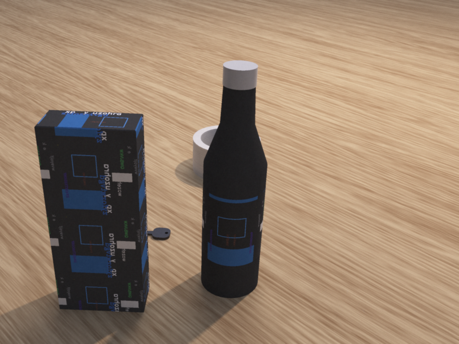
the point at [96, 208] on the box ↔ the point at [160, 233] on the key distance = 176mm.
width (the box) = 86mm.
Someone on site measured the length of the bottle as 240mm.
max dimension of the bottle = 240mm.
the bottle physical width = 59mm.
